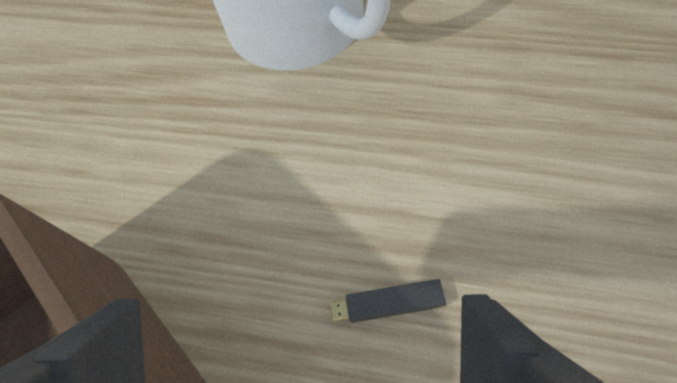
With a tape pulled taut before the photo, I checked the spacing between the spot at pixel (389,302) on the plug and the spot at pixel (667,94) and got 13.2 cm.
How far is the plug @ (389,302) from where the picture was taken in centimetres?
14.1

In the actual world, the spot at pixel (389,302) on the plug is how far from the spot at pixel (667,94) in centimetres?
13.2

